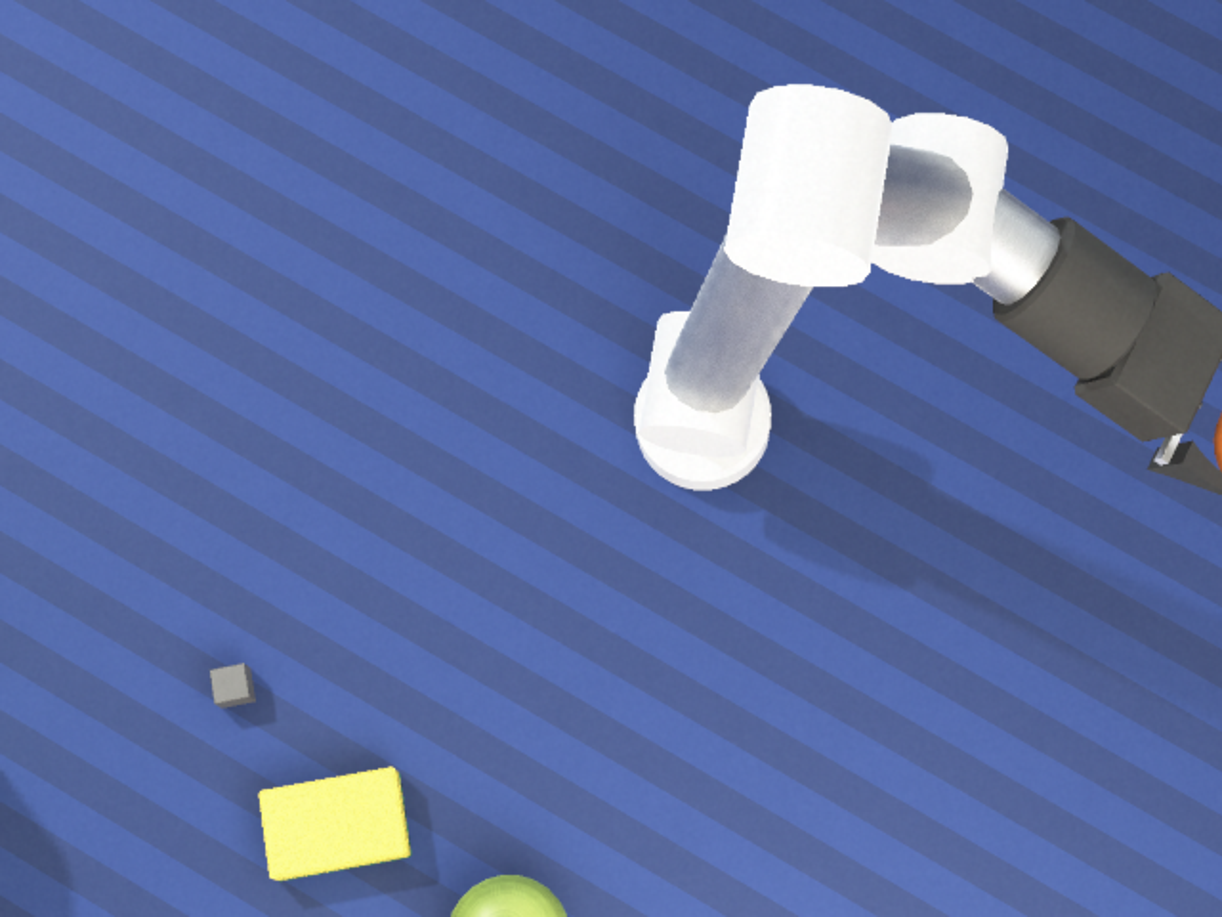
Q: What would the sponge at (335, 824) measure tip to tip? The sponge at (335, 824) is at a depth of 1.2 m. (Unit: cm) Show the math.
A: Distance from the camera ~ 120.0 cm (as stated)
Opposite edges: (264, 837), (403, 811)
Size in pixels = sqrt((403 - 264)**2 + (837 - 811)**2) = 141 px
Focal length ~ 2270 px
Physical size = distance from the camera * size in pixels / focal length = 120.0 * 141 / 2270 = 7.5 cm
